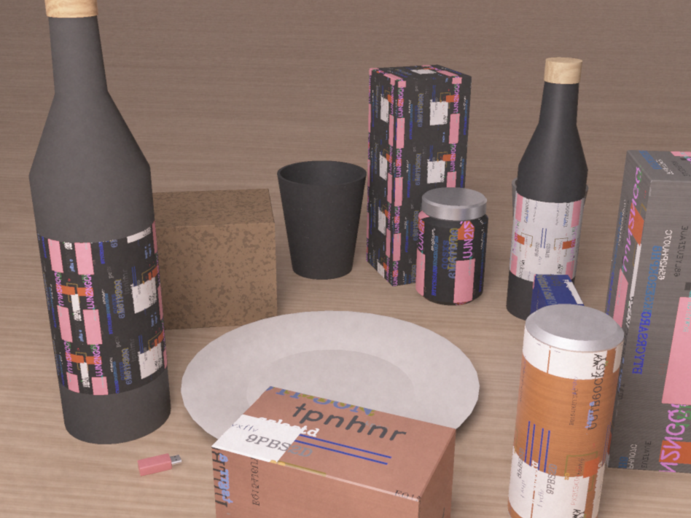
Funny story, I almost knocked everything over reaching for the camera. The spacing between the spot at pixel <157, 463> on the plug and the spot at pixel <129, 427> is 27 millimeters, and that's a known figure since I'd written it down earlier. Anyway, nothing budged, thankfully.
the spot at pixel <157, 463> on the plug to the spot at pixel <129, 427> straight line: 27 millimeters
